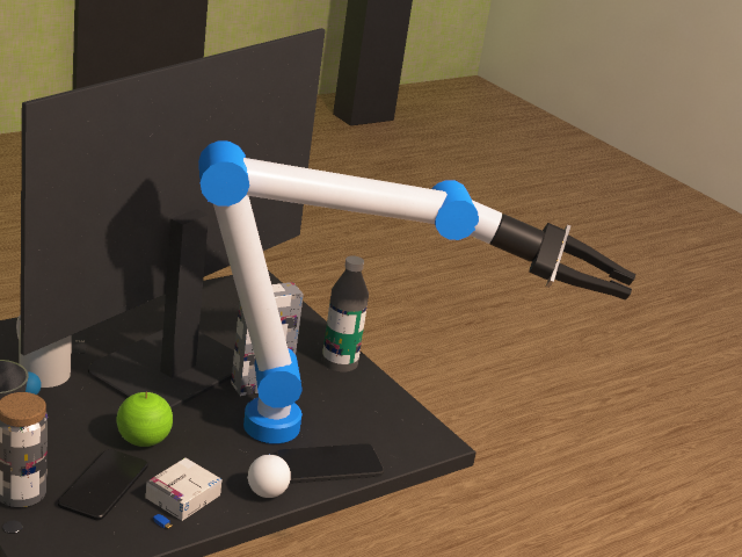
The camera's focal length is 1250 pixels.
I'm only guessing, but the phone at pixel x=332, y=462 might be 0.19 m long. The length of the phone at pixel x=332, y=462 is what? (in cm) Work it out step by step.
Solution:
Distance from the camera ≈ 183.5 cm
Edges: (288, 466), (379, 459)
Size in pixels = √((379 - 288)² + (466 - 459)²) = 91 px
Real size = distance from the camera · size in pixels / focal length = 183.5 · 91 / 1250 = 13.4 cm
